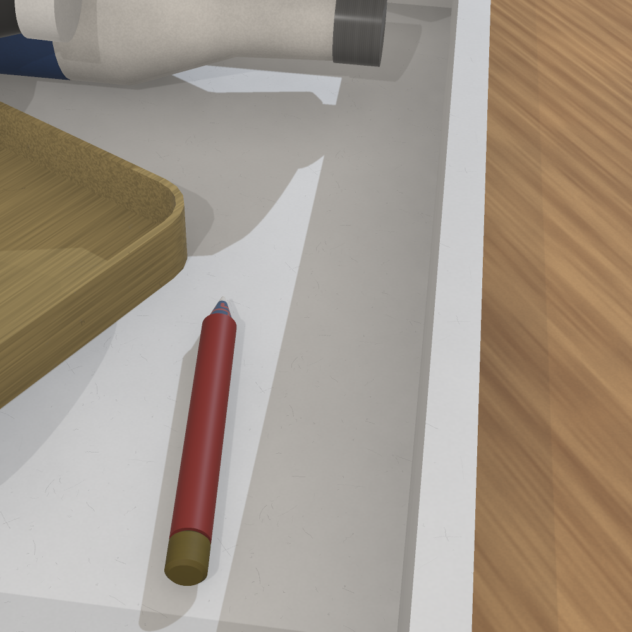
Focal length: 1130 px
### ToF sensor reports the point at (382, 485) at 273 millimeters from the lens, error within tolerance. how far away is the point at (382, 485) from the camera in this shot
The z-distance from the camera to the point at (382, 485) is 273 millimeters.

